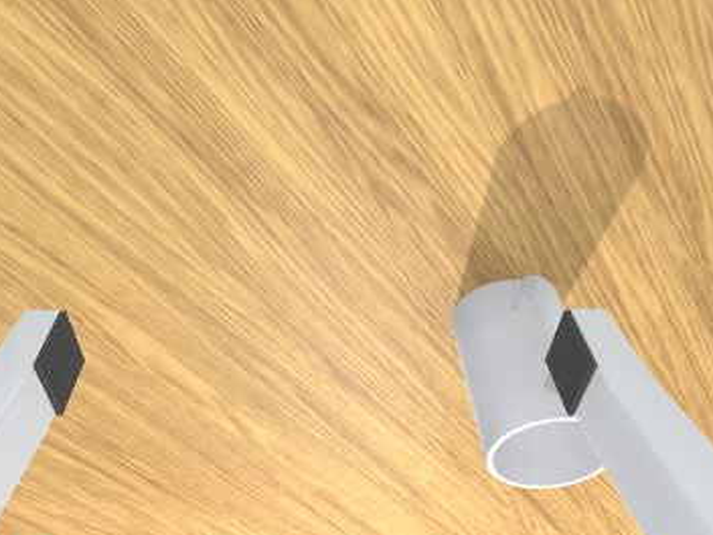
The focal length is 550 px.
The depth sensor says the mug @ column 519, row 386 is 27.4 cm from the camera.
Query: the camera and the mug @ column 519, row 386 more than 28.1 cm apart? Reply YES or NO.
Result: NO
